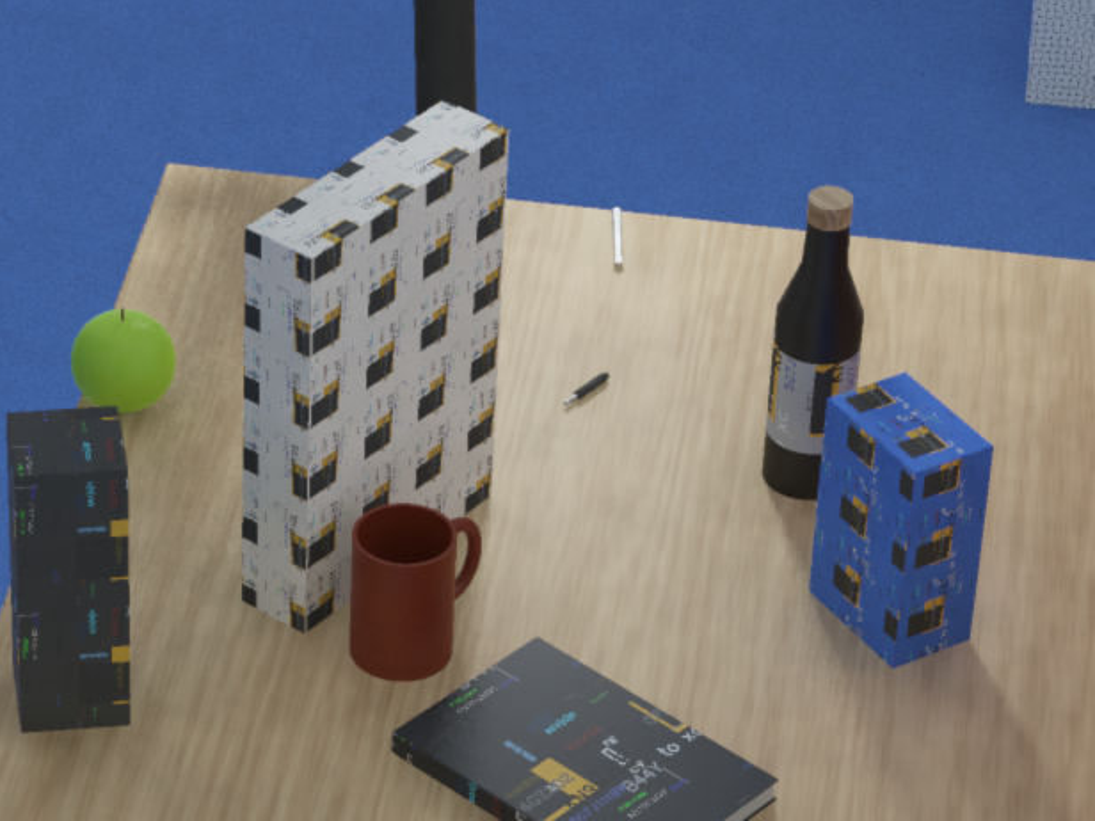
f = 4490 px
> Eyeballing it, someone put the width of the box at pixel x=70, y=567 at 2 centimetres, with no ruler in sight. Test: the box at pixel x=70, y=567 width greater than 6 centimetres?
Yes.
